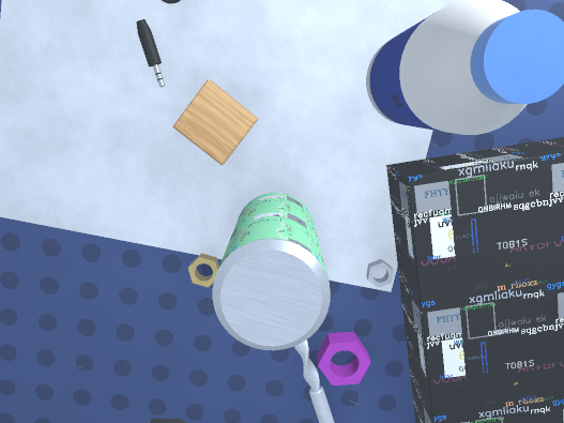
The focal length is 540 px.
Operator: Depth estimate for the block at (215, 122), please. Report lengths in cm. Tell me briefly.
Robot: It's 33.3 centimeters away.
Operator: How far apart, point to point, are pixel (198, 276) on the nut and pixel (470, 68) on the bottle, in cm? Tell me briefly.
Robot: Just about 23.2 centimeters.
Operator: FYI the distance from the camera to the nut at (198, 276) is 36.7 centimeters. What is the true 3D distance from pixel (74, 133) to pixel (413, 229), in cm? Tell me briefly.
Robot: 22.6 centimeters
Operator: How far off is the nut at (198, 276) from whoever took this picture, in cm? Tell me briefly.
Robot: The depth is 36.7 centimeters.
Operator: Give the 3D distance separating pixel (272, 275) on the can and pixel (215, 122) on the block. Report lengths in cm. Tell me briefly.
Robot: I get 13.5 centimeters.
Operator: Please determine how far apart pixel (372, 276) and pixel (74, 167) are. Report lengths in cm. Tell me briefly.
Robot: It comes to 21.4 centimeters.
